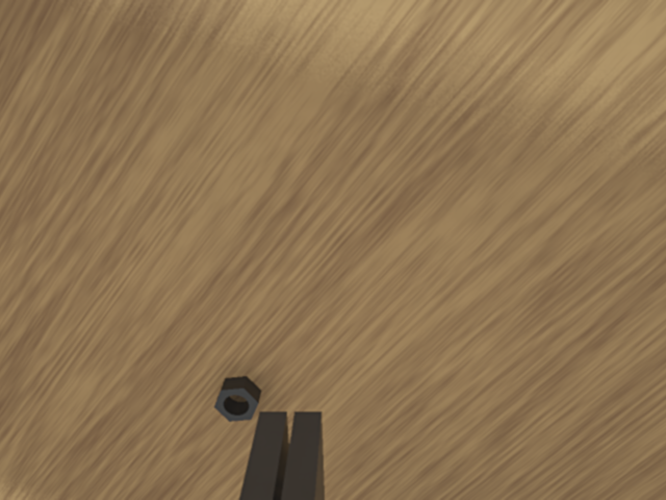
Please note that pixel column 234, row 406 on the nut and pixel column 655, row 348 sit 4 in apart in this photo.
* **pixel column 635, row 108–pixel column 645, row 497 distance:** 4.2 in.
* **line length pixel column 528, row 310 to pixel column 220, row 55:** 3.4 in.
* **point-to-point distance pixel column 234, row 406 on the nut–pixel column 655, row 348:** 4 in.
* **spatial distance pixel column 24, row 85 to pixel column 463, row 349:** 4.3 in.
